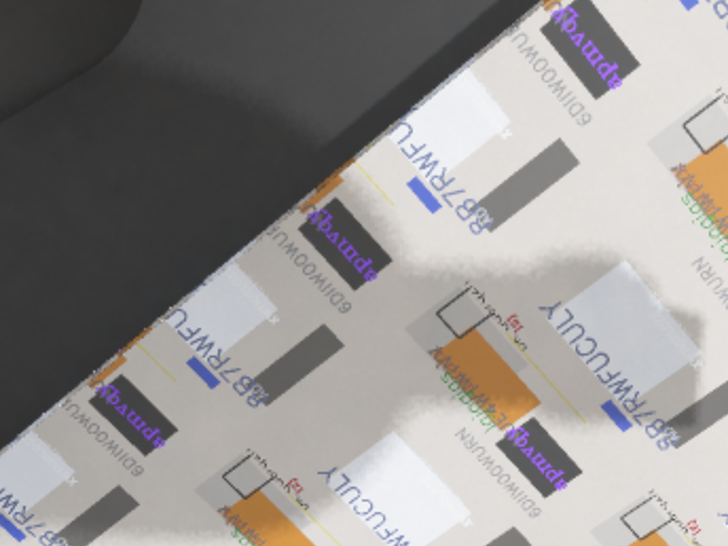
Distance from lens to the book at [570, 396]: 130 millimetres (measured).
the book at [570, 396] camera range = 130 millimetres
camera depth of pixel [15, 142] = 142 millimetres
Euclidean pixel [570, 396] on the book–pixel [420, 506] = 28 millimetres
